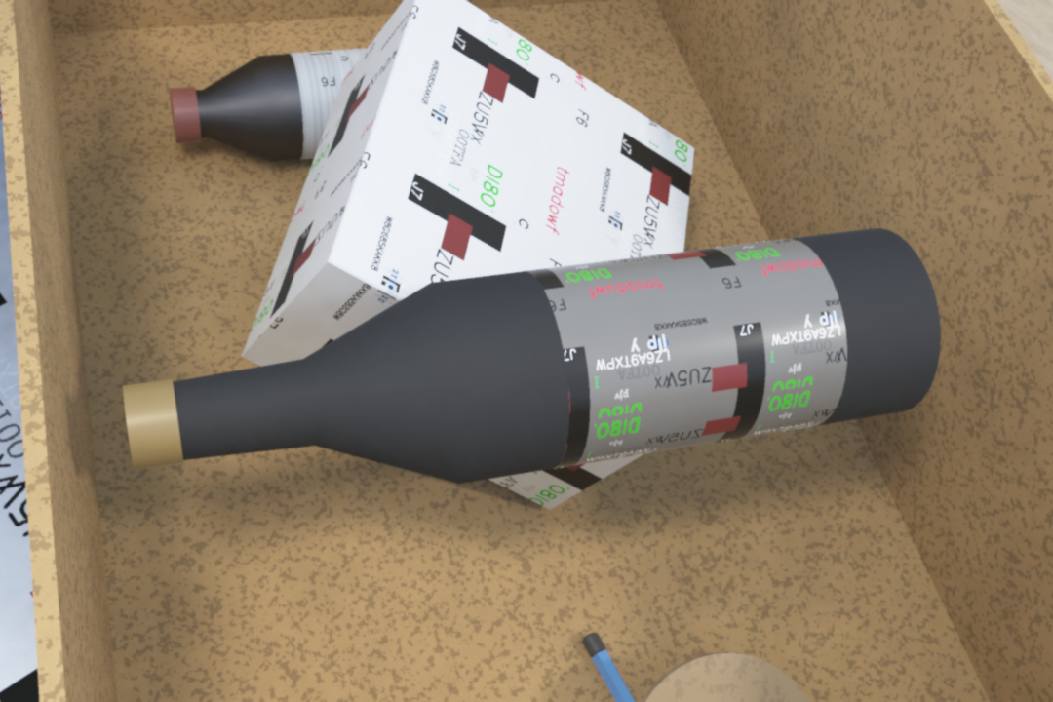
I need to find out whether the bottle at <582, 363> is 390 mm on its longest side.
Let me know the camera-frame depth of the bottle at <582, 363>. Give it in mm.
It's roughly 439 mm from the lens.
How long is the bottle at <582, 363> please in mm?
301 mm end to end.
